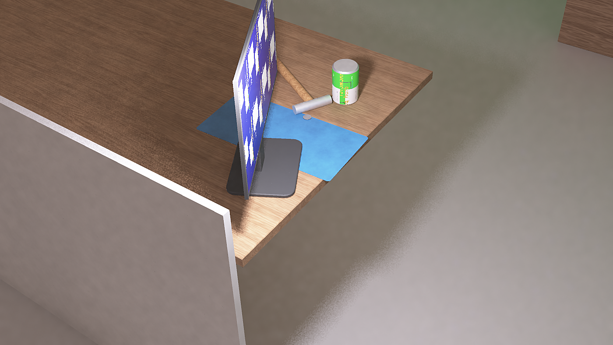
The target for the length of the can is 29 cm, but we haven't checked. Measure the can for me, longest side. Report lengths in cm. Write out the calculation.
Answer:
Distance from the camera ≈ 206.3 cm
Endpoints: (345, 58), (345, 104)
Size in the image = 104 - 58 = 46 px
Focal length ≈ 750 px
Physical size = distance from the camera * size in the image / focal length = 206.3 * 46 / 750 = 12.7 cm
